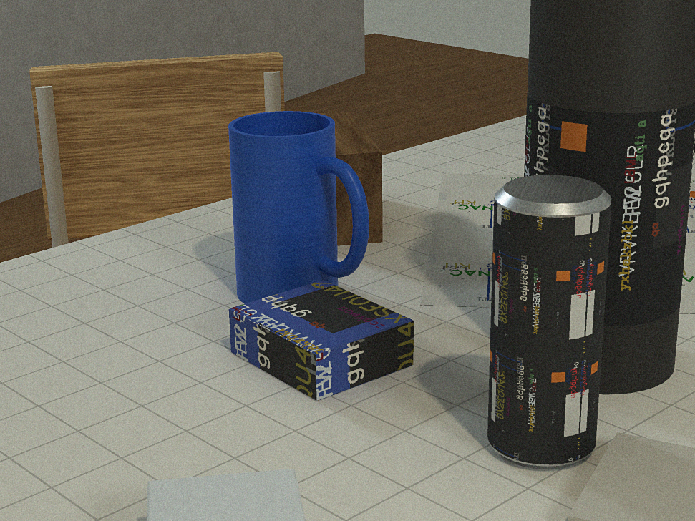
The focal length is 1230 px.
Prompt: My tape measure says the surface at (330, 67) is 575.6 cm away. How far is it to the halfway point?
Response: 287.8 cm

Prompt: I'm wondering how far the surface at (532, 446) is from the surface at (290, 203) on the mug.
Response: 24.5 cm

